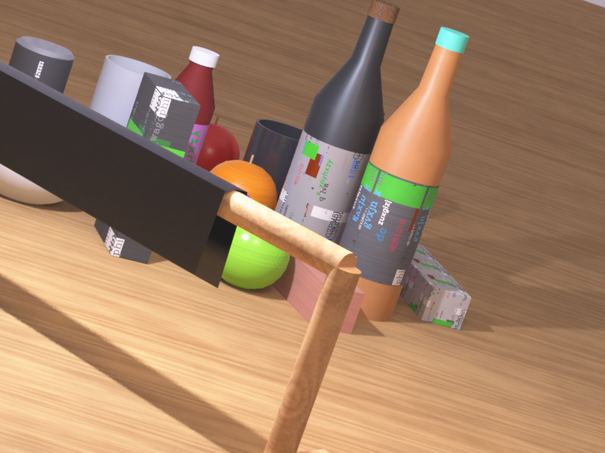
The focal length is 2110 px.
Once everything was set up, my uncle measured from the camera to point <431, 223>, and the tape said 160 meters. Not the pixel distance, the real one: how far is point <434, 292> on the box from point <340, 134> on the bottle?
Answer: 0.2 meters.
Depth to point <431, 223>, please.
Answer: 160 meters can't be right. It looks like about 2.69 meters.
